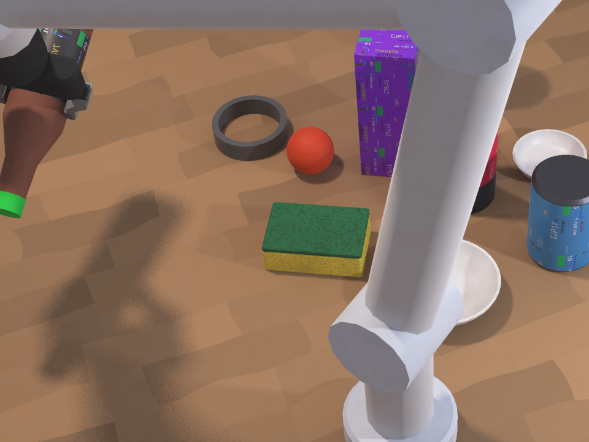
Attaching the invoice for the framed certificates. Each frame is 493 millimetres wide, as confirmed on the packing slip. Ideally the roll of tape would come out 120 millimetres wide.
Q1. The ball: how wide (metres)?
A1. about 0.05 m

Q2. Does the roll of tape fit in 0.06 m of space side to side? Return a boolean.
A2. false

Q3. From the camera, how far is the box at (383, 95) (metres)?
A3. about 1.35 m

